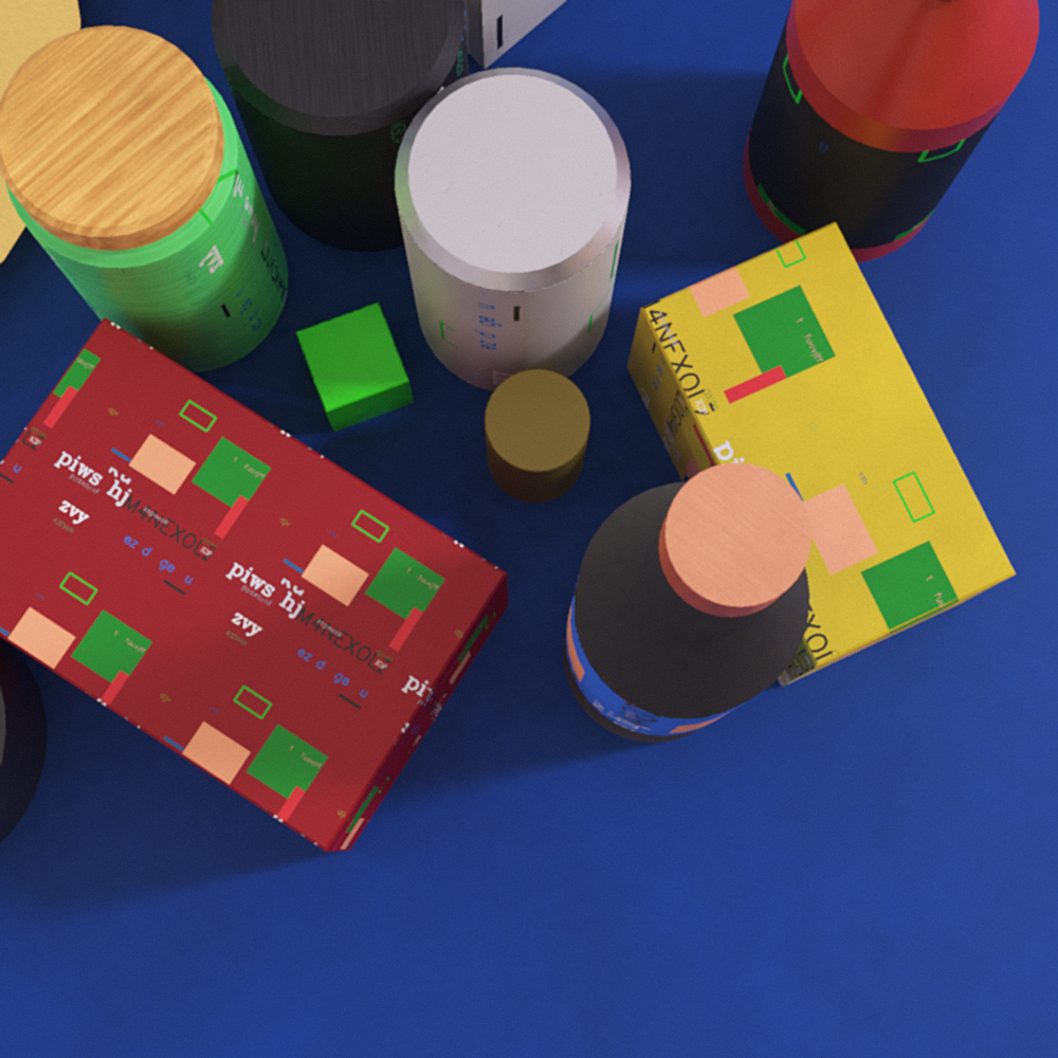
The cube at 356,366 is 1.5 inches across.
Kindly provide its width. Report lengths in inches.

The stated value is 1.5 inches.

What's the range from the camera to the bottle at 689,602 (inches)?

The camera is 19.6 inches from the bottle at 689,602.

